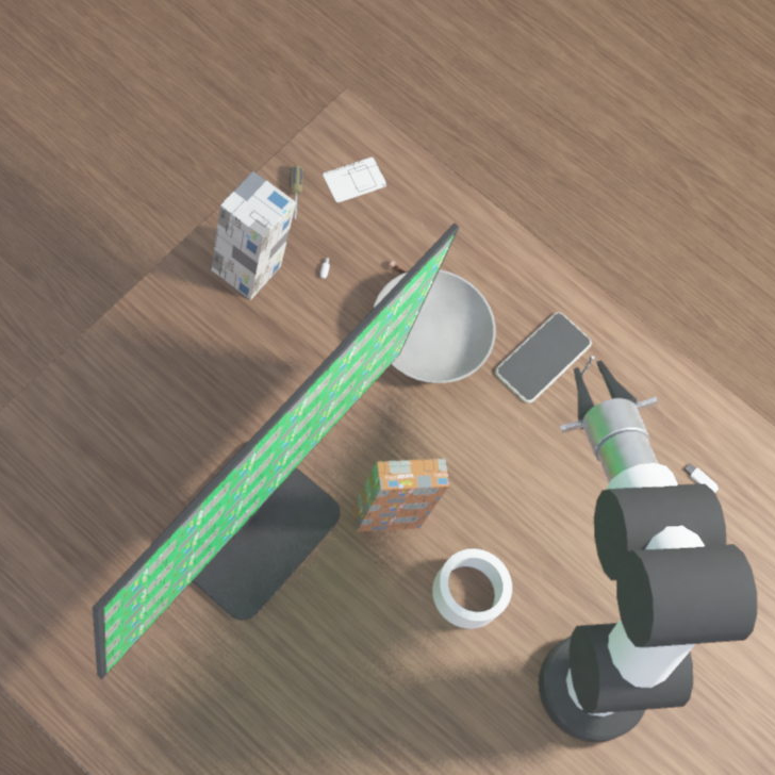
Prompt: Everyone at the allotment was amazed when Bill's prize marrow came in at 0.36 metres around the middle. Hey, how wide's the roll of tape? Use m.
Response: approximately 0.11 metres

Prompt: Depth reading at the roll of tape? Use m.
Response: approximately 1.94 metres

